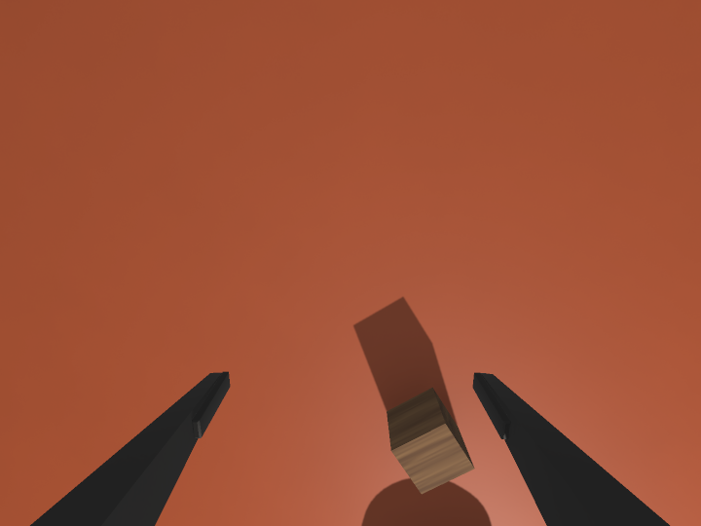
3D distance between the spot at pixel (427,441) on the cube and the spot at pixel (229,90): 208 mm
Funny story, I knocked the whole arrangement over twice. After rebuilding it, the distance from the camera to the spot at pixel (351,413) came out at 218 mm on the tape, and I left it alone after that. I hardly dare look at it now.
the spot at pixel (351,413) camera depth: 218 mm
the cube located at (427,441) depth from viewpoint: 183 mm
